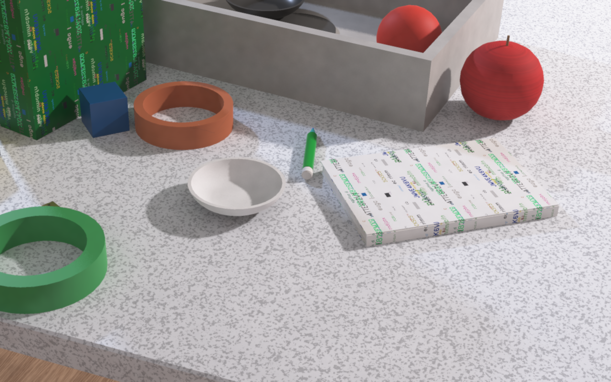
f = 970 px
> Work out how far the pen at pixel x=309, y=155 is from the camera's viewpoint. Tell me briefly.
About 0.869 meters from the camera.
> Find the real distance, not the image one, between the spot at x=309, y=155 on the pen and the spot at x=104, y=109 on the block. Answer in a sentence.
That's roughly 0.194 meters.
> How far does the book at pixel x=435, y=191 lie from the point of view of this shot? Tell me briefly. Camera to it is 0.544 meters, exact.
Based on your figure, 0.544 meters.
